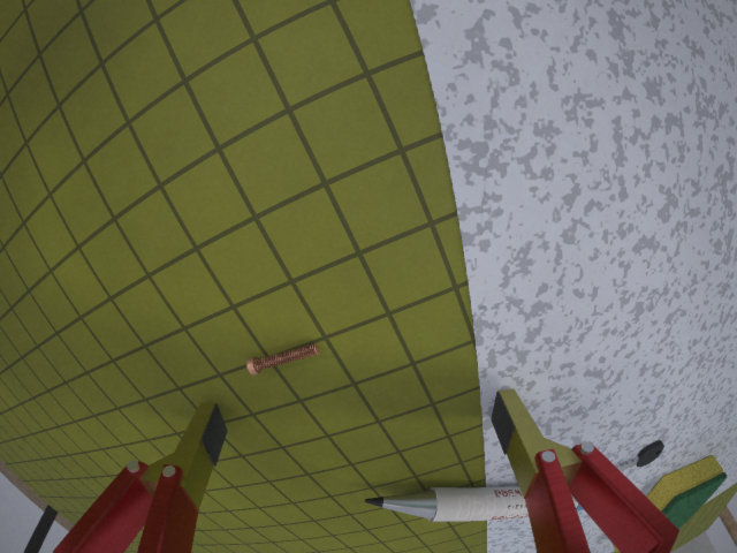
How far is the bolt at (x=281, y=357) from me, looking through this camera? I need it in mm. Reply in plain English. Seen from the camera, the bolt at (x=281, y=357) lies at a depth of 120 millimetres.
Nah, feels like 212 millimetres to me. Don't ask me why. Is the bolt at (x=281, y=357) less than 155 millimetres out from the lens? Yes.
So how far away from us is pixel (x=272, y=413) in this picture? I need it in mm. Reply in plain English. The depth of pixel (x=272, y=413) is 138 millimetres.
